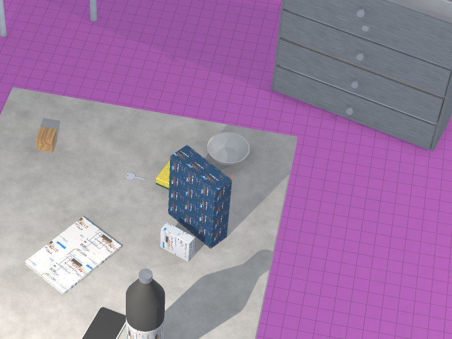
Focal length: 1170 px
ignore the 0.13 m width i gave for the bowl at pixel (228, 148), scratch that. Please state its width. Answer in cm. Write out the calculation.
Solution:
Depth ≈ 320.0 cm
Edge pixels: (207, 148), (249, 148)
Size in pixels = 249 - 207 = 42 px
Physical size = depth · size in pixels / focal length = 320.0 · 42 / 1170 = 11.5 cm
